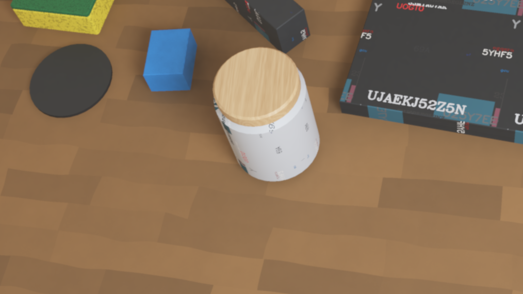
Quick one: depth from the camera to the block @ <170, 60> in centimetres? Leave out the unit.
93.9

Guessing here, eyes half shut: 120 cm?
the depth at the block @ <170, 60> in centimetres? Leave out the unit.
93.9

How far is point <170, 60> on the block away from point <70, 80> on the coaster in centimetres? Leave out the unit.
12.9

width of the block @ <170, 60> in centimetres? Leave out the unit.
5.2

